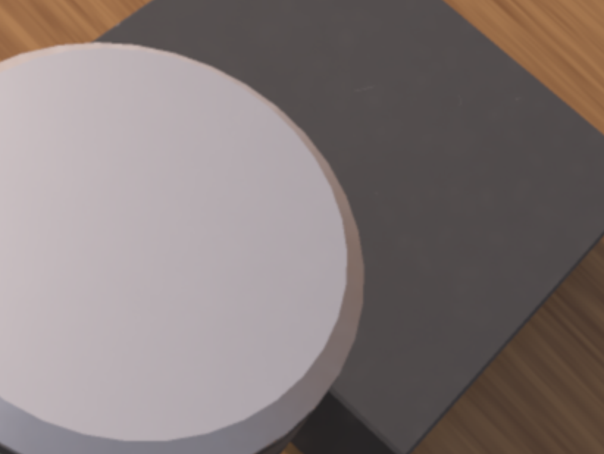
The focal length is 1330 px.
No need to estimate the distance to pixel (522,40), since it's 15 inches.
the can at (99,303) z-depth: 7 inches
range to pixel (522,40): 15 inches
